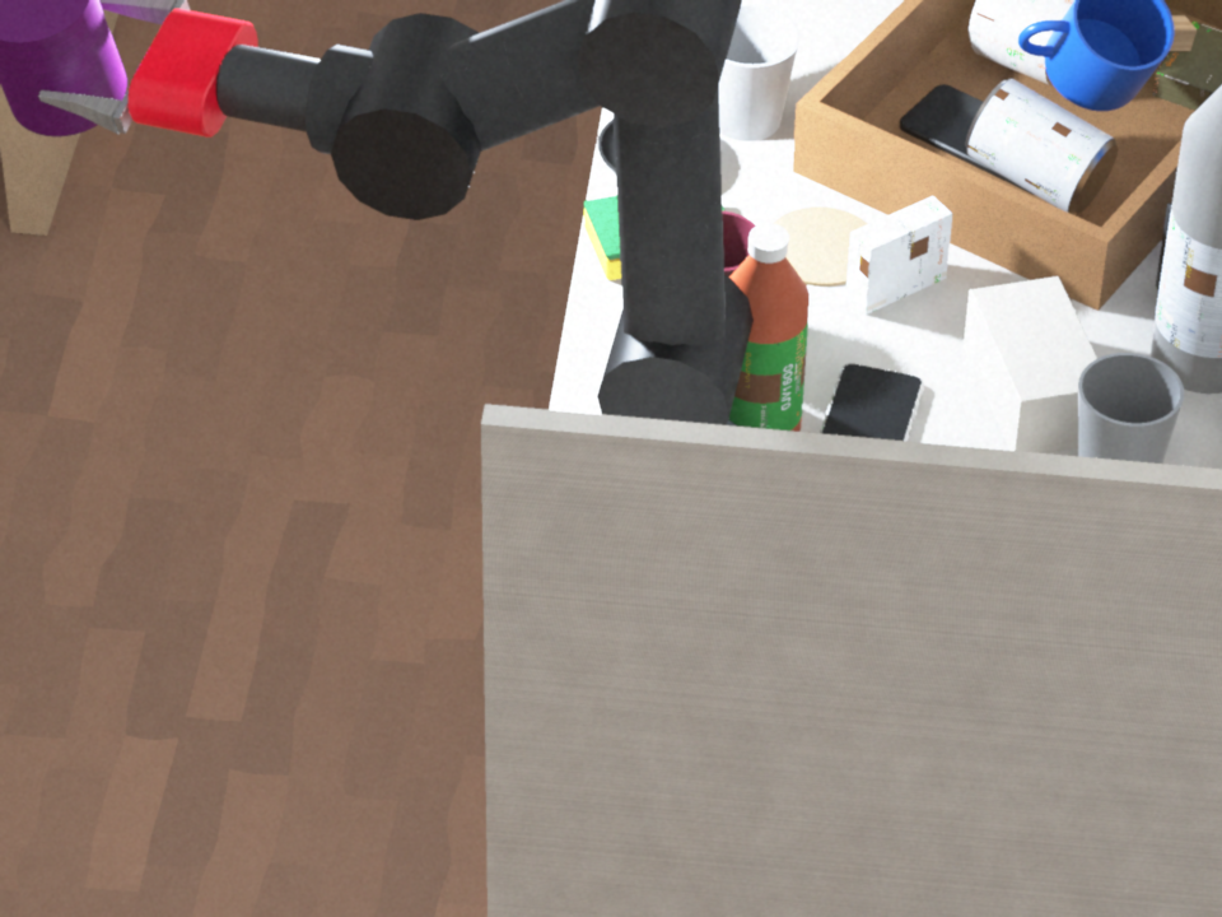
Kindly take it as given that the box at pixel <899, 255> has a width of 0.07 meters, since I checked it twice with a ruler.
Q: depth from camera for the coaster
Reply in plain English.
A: That's 2.48 meters.
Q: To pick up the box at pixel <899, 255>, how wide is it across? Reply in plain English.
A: From what you told me, 0.07 meters.
